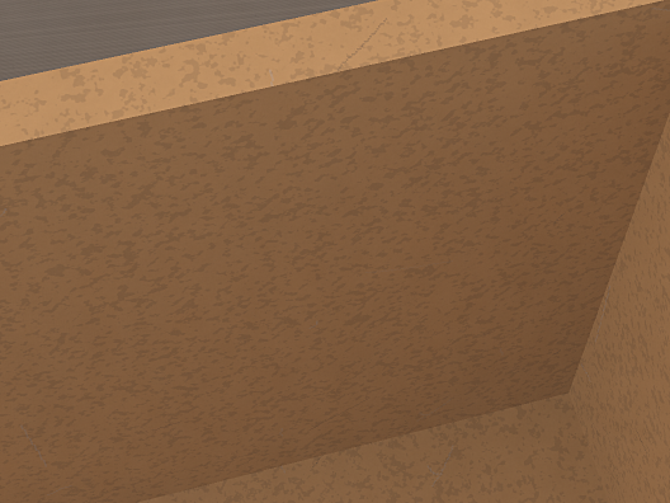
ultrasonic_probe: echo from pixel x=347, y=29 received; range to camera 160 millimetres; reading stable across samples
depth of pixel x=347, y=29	160 millimetres
